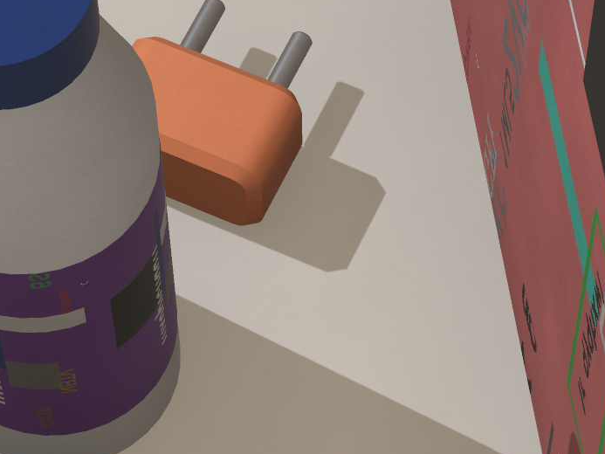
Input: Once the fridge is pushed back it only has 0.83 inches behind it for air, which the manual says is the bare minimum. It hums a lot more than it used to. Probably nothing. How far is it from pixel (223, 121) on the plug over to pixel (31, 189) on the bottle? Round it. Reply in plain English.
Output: Close to 4 inches.
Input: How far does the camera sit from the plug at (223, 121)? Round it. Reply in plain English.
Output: The plug at (223, 121) sits about 23 inches away.
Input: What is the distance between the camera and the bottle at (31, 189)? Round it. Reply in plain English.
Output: Estimated at 19 inches.
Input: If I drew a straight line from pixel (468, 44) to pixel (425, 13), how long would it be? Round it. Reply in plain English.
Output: Looks like 1 inch.
